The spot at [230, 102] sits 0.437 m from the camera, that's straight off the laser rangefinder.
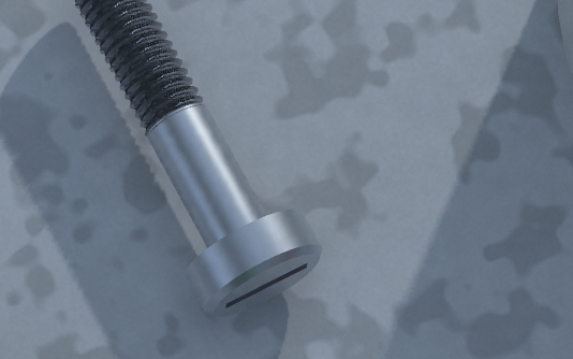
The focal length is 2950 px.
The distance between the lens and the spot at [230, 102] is 0.437 m.
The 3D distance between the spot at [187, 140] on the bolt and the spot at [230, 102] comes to 0.019 m.
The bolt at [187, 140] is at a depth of 0.42 m.
